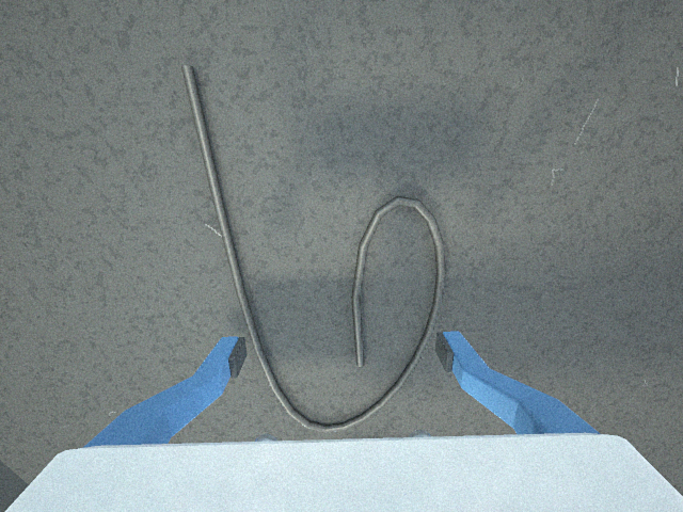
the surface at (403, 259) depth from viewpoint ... 16 centimetres
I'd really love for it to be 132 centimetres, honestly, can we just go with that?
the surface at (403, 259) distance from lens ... 16 centimetres
